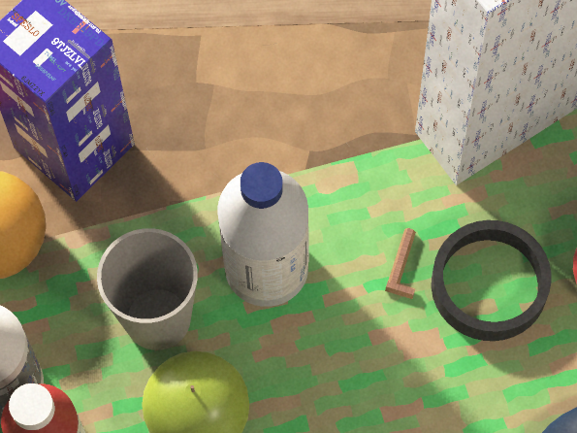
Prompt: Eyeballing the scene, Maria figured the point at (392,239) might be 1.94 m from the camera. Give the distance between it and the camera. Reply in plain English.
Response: The distance between the lens and the point at (392,239) is 1.46 m.

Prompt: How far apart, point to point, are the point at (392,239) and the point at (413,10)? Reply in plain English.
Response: As the crow flies, the point at (392,239) to the point at (413,10) is 0.85 m.

